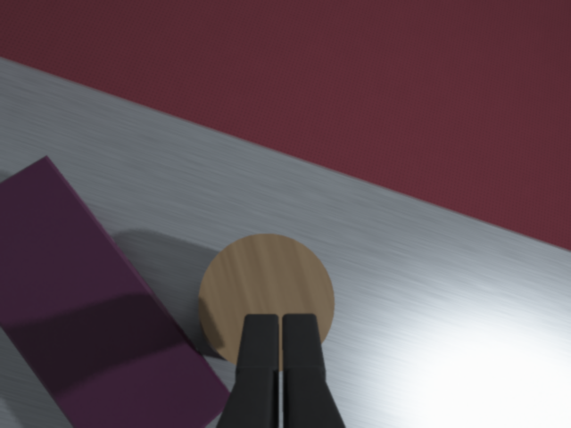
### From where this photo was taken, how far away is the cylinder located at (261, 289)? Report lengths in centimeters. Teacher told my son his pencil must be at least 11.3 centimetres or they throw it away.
About 13.6 centimetres from the camera.

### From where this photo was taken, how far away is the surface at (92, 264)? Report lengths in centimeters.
Around 13.9 centimetres.

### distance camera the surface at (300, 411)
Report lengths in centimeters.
Approximately 7 centimetres.

